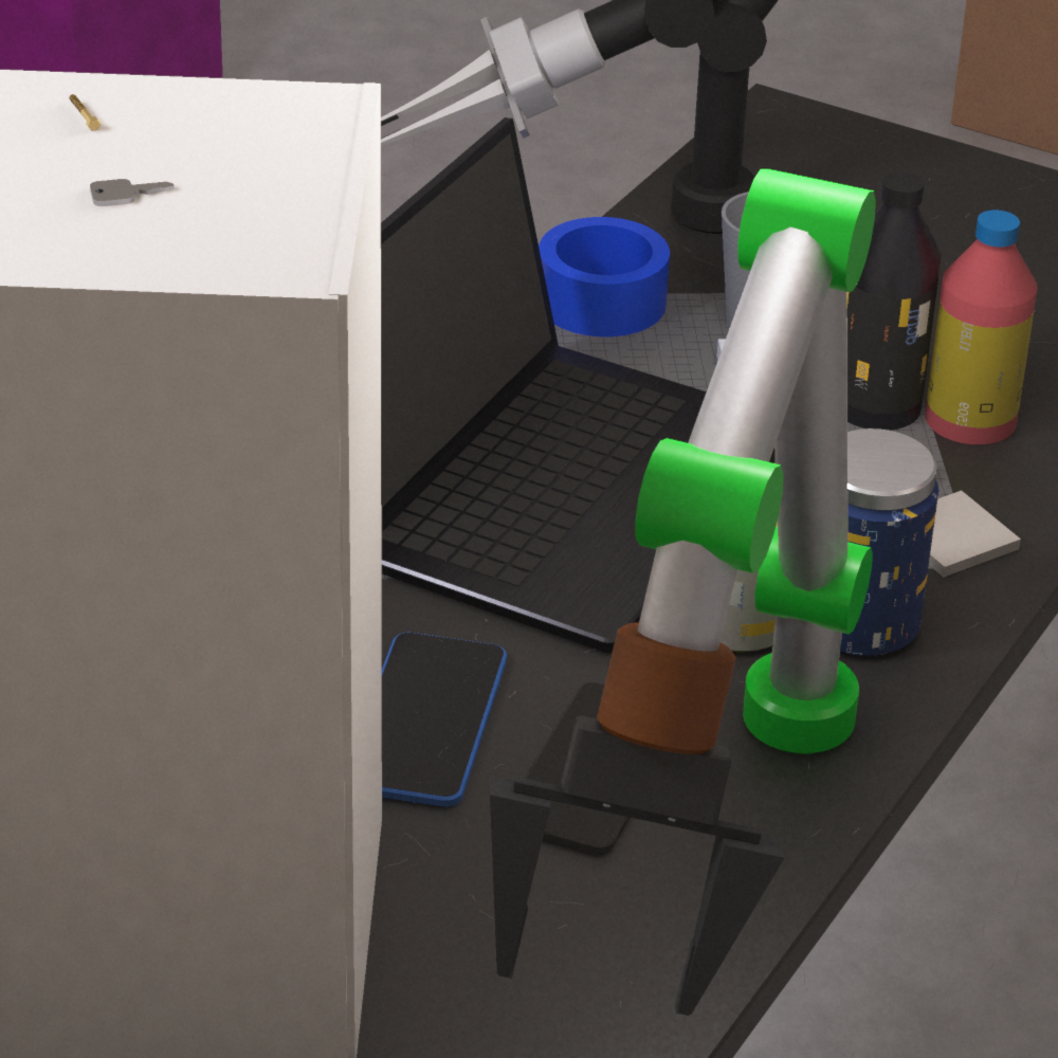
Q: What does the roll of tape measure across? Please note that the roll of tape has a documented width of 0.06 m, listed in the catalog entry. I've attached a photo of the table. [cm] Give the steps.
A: True size = 6.0 cm (given)
No estimate is needed, so the answer is 6.0 cm.
